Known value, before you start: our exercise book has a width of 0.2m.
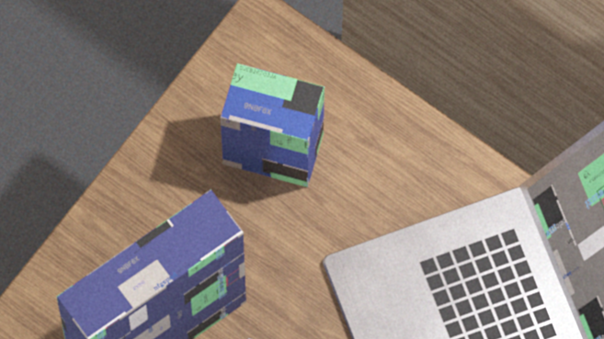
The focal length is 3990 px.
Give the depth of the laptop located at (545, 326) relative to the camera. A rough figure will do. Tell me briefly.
Around 4.3m.

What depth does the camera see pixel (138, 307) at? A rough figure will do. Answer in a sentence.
I'd say 4.1m.

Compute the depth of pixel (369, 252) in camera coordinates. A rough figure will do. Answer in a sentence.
The camera is 4.4m from pixel (369, 252).

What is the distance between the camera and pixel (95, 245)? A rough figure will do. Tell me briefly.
Estimated at 4.4m.

